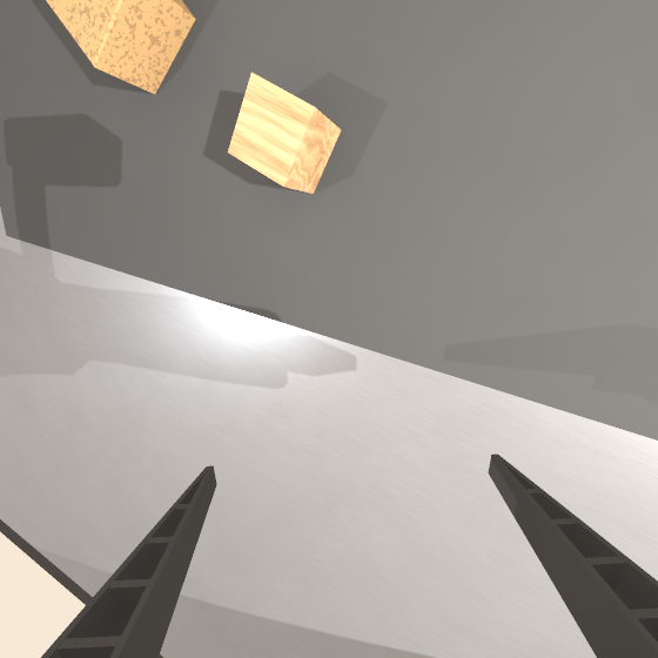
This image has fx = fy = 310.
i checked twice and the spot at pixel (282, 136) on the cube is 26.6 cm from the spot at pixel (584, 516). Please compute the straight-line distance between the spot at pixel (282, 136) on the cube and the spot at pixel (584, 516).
The spot at pixel (282, 136) on the cube and the spot at pixel (584, 516) are 26.6 cm apart.

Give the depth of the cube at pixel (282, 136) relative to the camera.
Seen from the camera, the cube at pixel (282, 136) lies at a depth of 14.5 cm.

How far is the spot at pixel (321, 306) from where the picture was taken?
The camera depth at the spot at pixel (321, 306) is 20.3 cm.

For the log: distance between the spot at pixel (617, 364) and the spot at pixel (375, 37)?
The straight-line distance between the spot at pixel (617, 364) and the spot at pixel (375, 37) is 20.1 cm.

